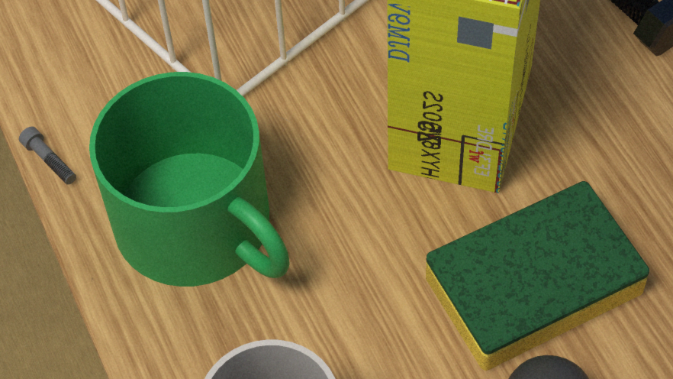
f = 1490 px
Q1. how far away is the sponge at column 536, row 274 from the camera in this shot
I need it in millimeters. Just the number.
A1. 794

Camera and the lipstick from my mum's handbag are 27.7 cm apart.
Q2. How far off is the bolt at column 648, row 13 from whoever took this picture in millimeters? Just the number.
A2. 881

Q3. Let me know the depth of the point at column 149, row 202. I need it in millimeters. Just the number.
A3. 852

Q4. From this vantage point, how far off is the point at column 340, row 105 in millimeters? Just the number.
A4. 889

